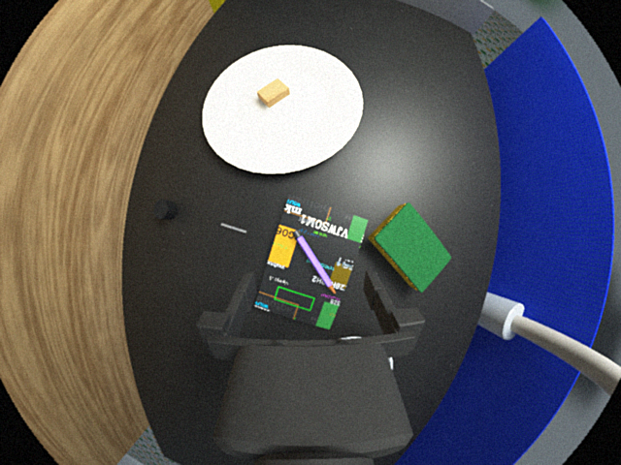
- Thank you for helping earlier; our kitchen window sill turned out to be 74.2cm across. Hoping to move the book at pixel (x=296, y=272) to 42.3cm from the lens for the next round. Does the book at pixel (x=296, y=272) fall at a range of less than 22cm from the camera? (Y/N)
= N
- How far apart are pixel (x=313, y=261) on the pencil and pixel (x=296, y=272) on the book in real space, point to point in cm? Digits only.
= 3.2
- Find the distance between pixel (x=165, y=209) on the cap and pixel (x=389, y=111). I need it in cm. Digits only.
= 40.4
